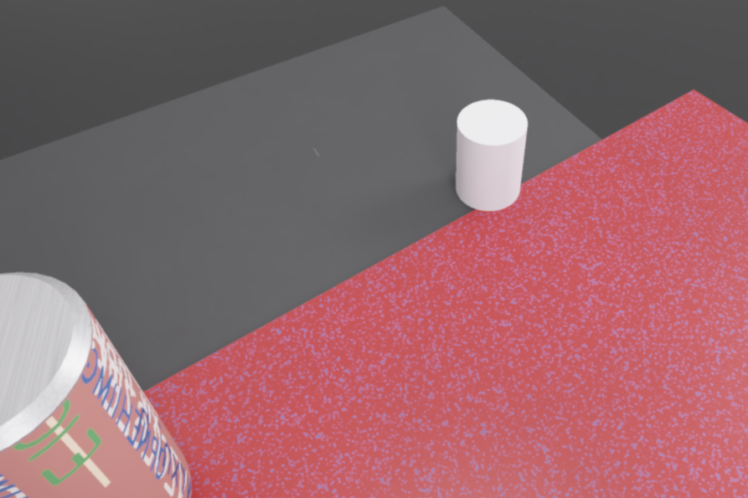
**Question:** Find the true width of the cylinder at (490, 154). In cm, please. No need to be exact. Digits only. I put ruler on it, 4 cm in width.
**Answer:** 4

